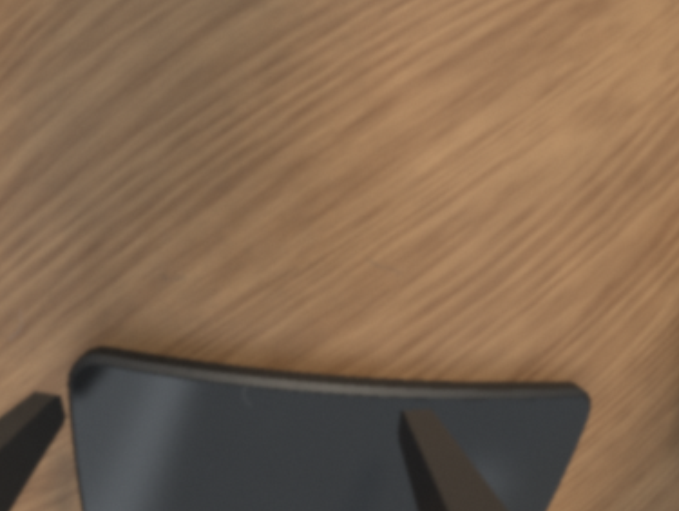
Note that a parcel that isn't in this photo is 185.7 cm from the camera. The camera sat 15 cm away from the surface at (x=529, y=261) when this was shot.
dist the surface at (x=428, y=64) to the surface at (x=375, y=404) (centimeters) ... 10.9
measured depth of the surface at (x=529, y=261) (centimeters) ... 15
